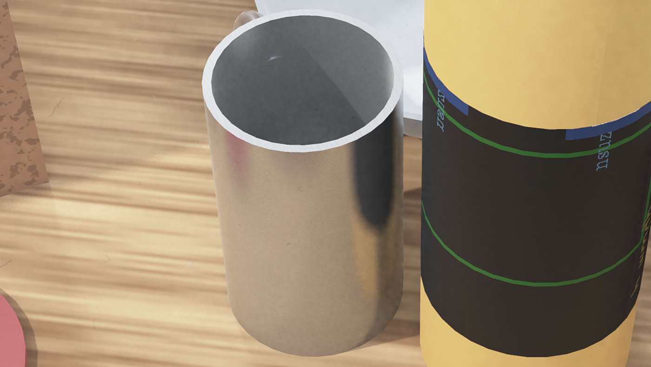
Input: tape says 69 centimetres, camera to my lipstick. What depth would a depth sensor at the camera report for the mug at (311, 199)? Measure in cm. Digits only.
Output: 55
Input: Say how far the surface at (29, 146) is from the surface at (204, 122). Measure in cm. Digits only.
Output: 7.6
